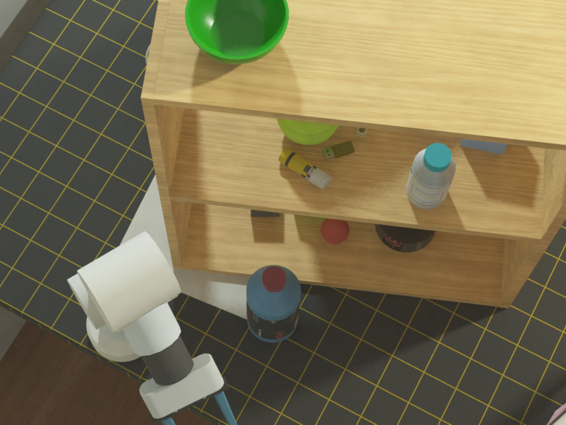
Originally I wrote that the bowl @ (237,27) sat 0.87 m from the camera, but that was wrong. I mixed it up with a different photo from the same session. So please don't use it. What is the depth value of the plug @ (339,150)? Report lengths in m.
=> 1.42 m
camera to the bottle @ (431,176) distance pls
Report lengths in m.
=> 1.33 m
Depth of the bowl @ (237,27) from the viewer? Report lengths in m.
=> 1.2 m
